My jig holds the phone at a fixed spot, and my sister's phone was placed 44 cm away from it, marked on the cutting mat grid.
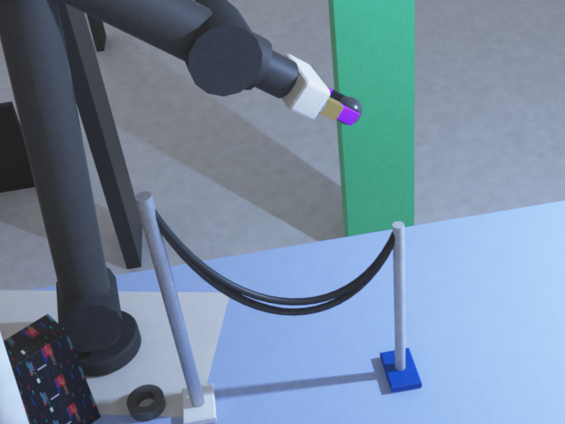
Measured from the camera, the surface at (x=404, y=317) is 117.7 cm away.
